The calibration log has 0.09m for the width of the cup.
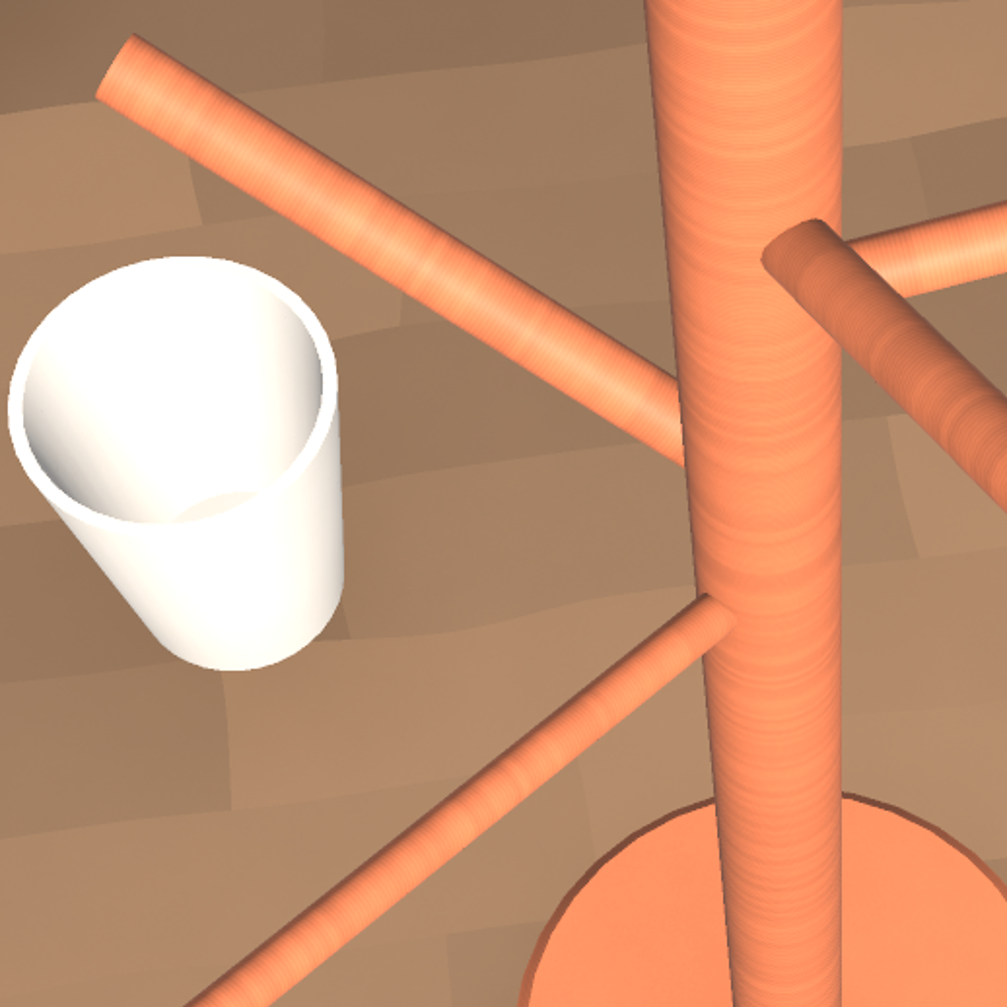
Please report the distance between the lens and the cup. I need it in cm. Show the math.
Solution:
Actual span = 9.0 cm (given)
Opposite edges: (85, 286), (336, 605)
Span in the image = √((336 − 85)² + (605 − 286)²) = 406 px
Focal length ≈ 3080 px
Depth = focal length × actual span ÷ span in the image = 3080 × 9.0 ÷ 406 = 68.3 cm
